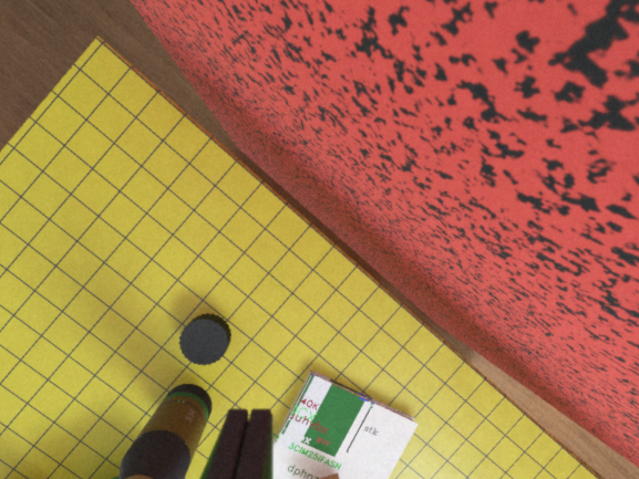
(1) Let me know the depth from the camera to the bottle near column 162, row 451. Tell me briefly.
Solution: It's roughly 21.7 cm from the lens.
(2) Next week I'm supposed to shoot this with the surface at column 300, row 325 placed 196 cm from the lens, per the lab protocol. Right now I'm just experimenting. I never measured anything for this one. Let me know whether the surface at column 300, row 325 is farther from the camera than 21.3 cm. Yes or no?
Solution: yes
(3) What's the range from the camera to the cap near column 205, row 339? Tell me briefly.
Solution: Approximately 28.3 cm.
